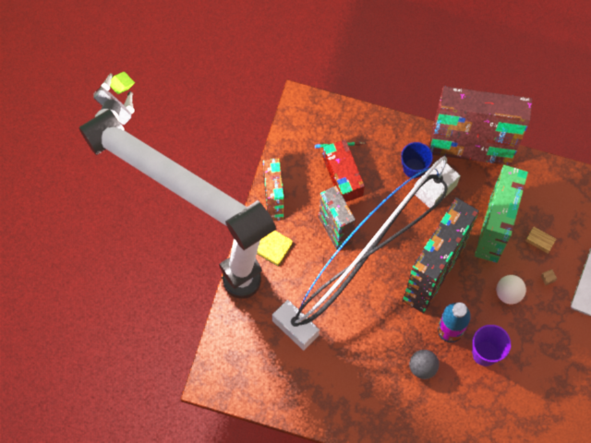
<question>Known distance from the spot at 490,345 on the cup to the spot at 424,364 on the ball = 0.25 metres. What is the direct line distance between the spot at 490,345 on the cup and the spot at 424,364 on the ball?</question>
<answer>0.25 metres.</answer>
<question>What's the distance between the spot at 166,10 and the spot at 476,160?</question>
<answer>~1.95 metres.</answer>
